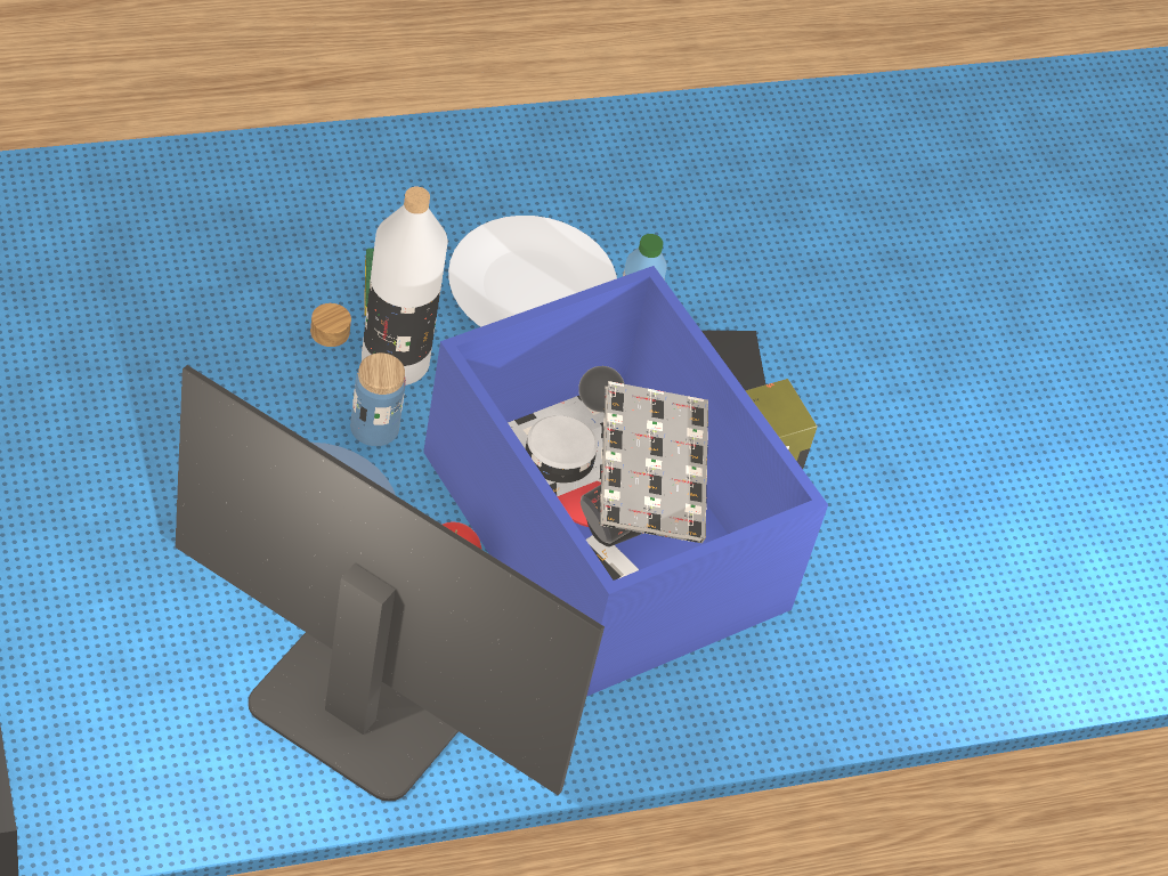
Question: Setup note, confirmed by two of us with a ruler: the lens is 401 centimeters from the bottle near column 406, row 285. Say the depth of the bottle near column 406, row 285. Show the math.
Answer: Distance ≈ 401.0 cm (from the question)
Answer: 401.0 cm
